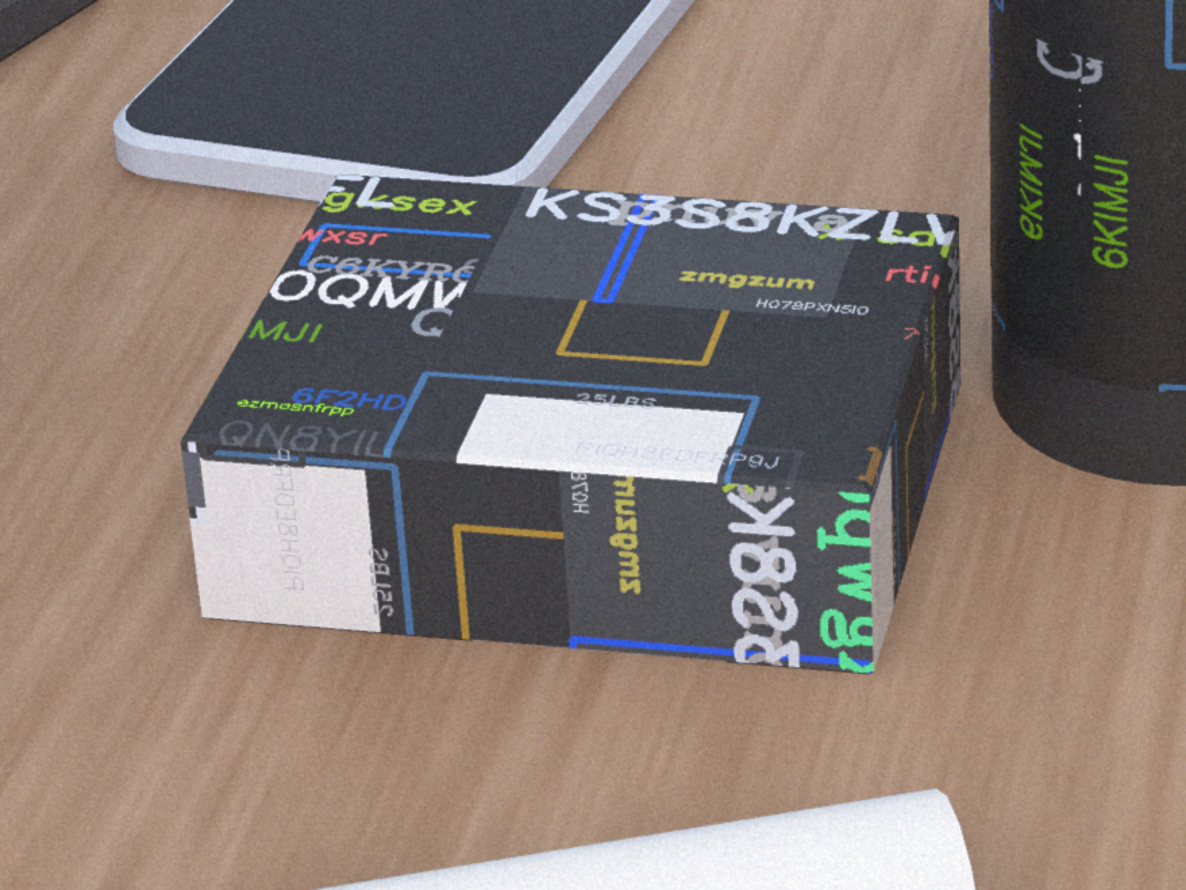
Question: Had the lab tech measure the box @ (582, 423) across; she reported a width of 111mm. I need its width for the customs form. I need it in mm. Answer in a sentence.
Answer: For the box @ (582, 423), the width is 111mm.

